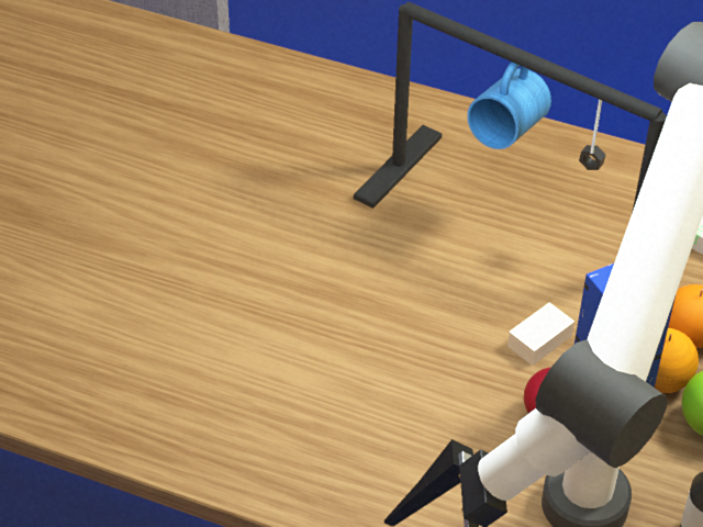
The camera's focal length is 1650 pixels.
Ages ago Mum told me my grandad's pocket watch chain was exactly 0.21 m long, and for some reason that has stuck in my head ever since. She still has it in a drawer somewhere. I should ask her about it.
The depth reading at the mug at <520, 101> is 1.88 m.
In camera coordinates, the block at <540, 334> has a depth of 1.88 m.
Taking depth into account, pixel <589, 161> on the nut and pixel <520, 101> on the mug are 0.11 m apart.
